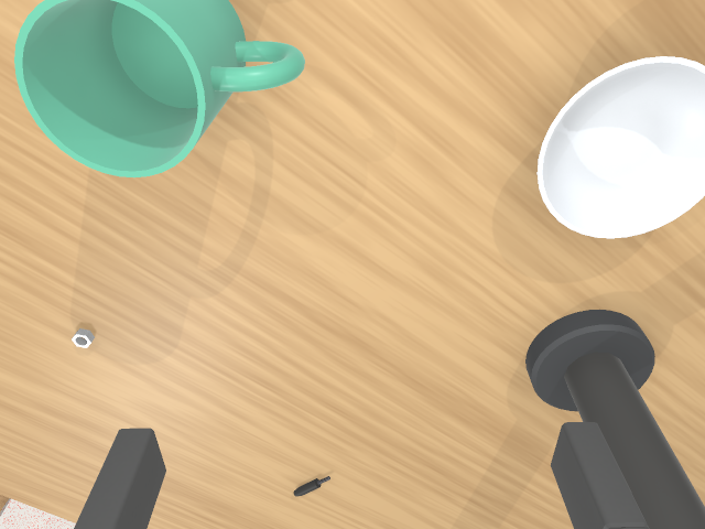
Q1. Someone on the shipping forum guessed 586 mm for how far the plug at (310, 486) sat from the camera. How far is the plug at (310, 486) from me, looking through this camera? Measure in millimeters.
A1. Roughly 502 mm.

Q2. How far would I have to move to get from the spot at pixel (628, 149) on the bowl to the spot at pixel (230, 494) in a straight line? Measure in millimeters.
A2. Roughly 457 mm.

